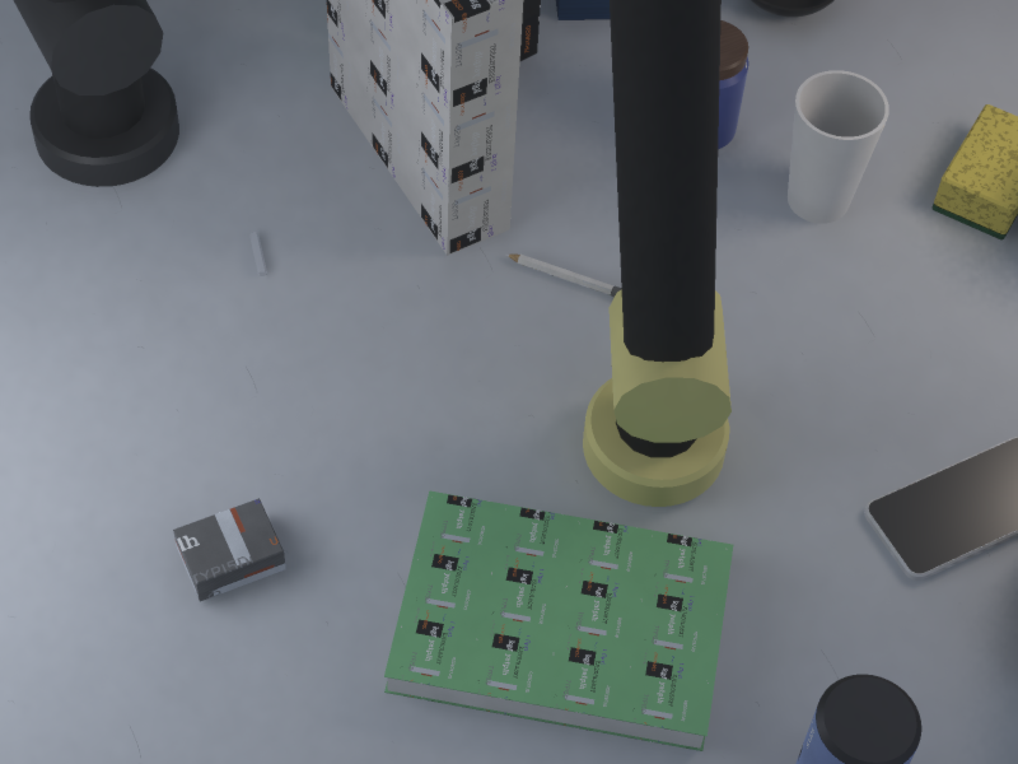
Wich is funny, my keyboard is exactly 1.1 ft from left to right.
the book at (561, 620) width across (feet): 0.5
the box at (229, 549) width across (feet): 0.2
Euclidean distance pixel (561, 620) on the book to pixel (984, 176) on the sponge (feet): 1.7
